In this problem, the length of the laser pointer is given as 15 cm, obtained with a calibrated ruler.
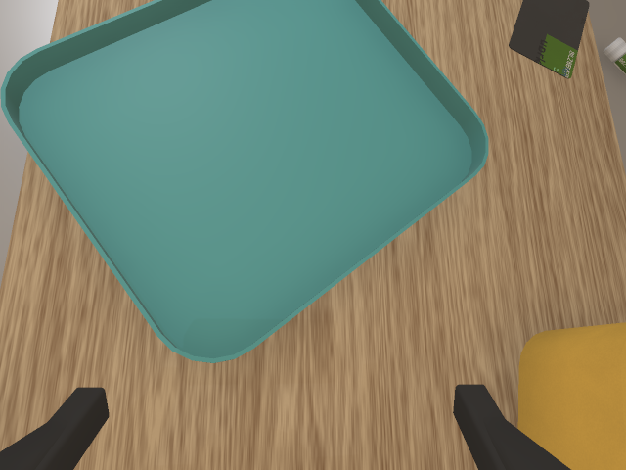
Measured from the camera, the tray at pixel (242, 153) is 25.2 cm away.
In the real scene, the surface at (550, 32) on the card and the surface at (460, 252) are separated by 20.3 cm, point to point.
